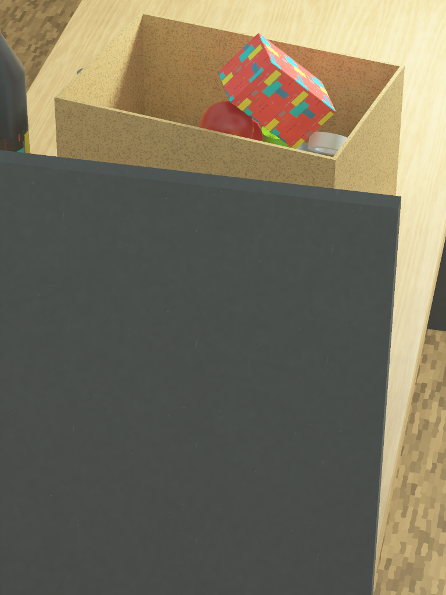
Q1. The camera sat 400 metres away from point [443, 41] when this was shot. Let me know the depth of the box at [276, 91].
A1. ~2.43 metres.

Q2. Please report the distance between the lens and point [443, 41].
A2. About 3.06 metres, going by the photo. Is 400 metres a typo?

